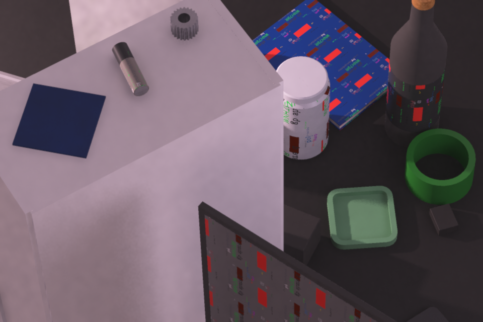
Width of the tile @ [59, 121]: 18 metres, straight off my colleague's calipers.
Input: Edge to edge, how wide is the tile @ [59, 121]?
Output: 18 metres can't be right. It looks like about 0.08 metres.
